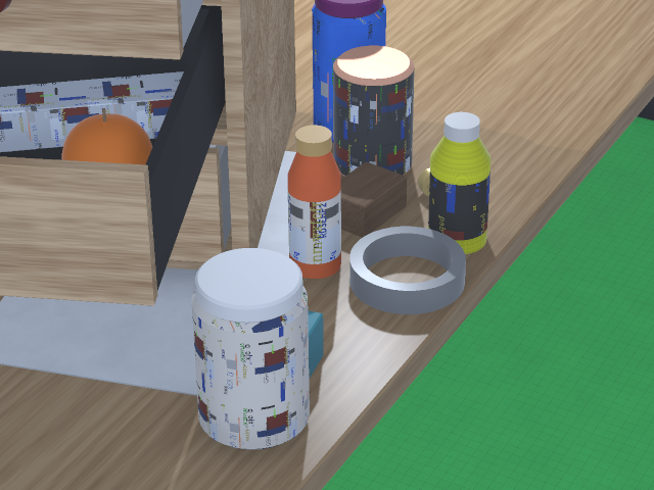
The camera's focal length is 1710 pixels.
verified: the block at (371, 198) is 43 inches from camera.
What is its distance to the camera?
From what you told me, 43 inches.
